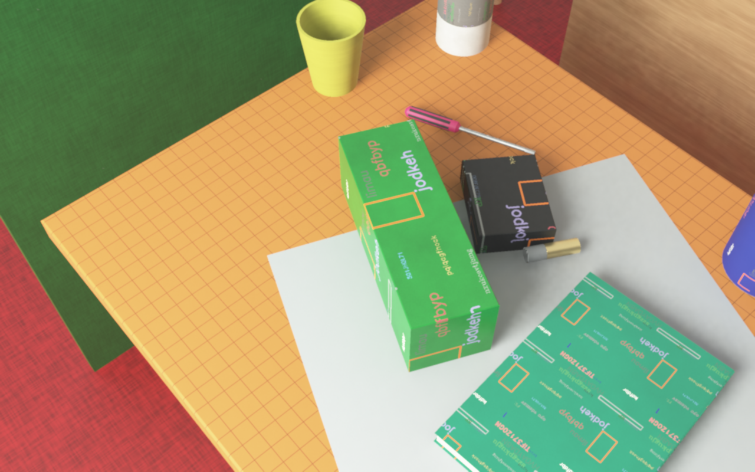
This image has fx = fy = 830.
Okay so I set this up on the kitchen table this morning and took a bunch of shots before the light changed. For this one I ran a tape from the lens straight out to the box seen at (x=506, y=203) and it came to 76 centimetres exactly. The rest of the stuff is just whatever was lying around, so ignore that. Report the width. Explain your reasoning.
Distance: about 76.0 cm (as stated)
Endpoints: (467, 210), (545, 193)
Span in the image = sqrt((545 - 467)^2 + (210 - 193)^2) = 80 px
Physical span = distance * span in the image / focal length = 76.0 * 80 / 830 = 7.3 cm
